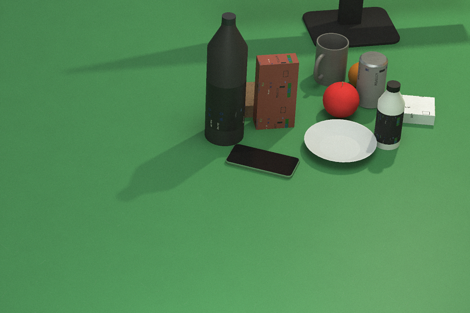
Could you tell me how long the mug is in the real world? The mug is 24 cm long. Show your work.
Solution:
True span = 24.0 cm (your figure)
So the length is 24.0 cm.
